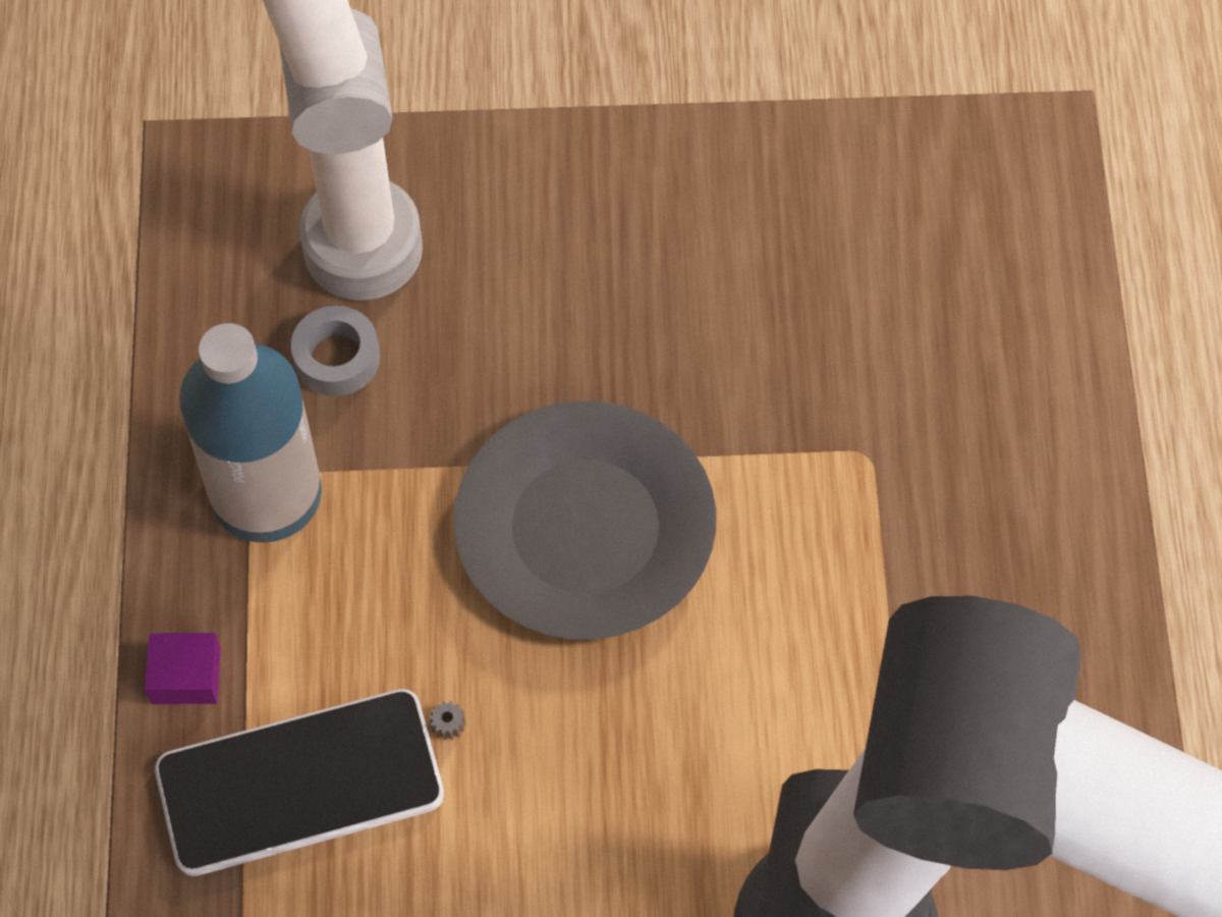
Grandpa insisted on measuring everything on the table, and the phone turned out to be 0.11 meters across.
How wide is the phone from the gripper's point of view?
0.11 meters
